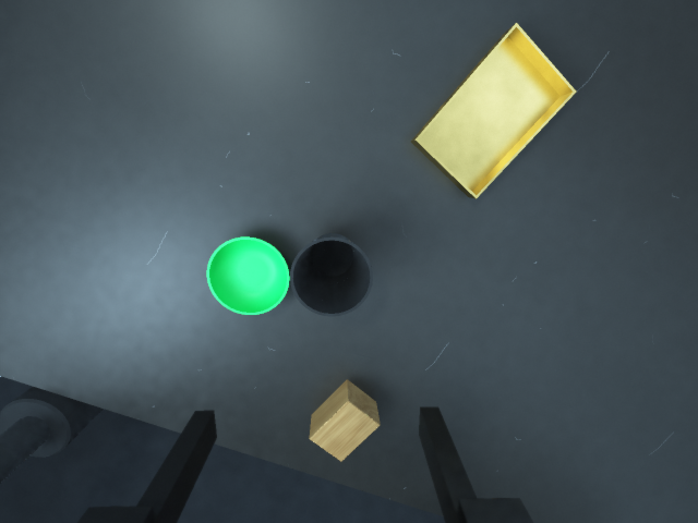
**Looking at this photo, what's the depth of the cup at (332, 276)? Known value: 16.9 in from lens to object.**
16.9 in

